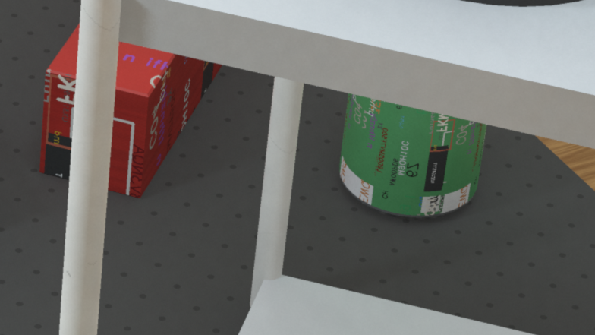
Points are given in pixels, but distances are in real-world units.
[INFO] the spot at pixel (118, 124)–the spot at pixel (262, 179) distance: 2.6in
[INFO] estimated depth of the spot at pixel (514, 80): 31.1in
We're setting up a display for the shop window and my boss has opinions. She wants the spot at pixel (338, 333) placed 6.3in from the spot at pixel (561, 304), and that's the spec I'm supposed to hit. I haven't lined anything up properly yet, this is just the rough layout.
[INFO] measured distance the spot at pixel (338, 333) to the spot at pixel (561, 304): 3.8in
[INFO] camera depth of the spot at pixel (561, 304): 46.6in
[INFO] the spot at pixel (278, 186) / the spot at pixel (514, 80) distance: 13.6in
